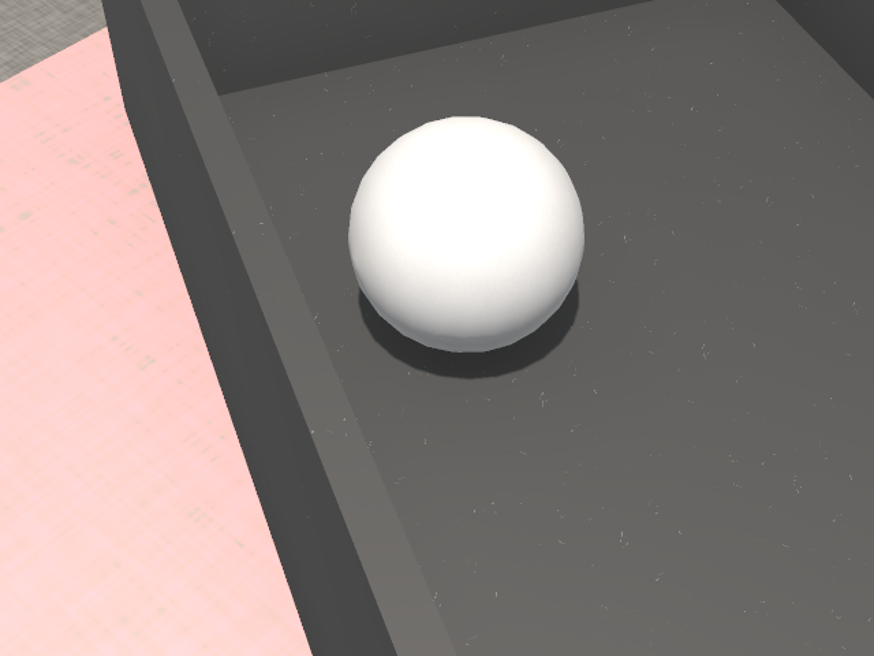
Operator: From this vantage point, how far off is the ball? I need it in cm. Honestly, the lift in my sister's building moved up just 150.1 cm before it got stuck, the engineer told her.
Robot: The depth is 34.2 cm.
